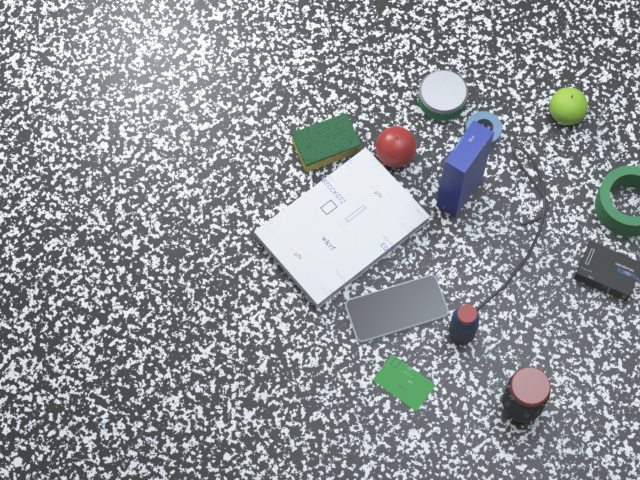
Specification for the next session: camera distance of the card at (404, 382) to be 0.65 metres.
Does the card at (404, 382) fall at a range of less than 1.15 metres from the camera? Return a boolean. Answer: false
